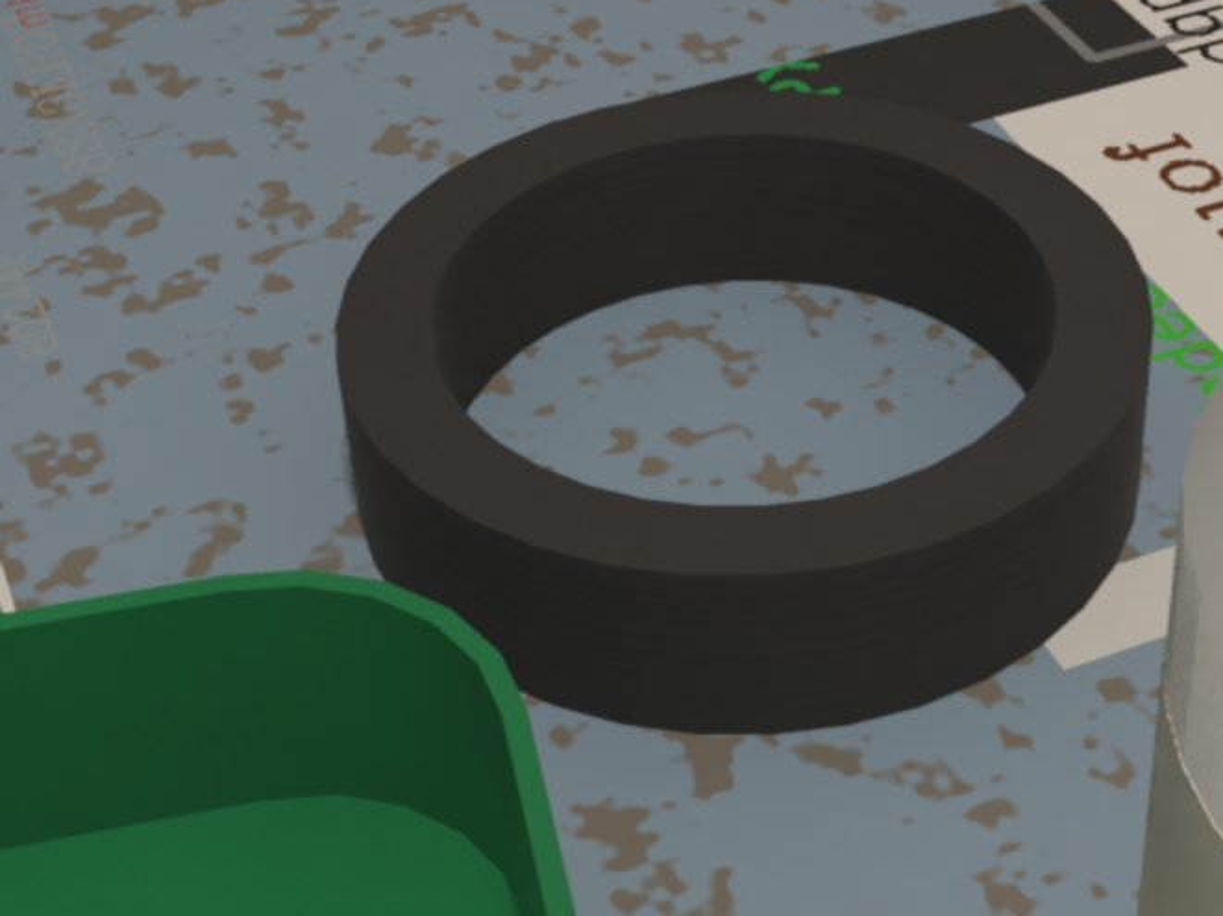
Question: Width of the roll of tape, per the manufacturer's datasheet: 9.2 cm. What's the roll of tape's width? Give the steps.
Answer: Actual span ≈ 9.2 cm (your figure)
There's nothing to calculate: the width is 9.2 cm.
